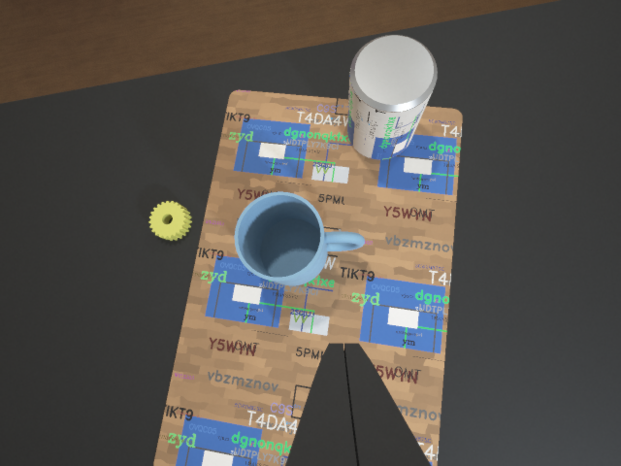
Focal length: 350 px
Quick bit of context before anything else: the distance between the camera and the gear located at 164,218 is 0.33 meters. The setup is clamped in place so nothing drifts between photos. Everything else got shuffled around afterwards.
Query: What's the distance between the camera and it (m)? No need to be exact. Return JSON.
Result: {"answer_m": 0.33}
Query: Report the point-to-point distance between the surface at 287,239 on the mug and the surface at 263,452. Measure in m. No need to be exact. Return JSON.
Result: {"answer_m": 0.18}
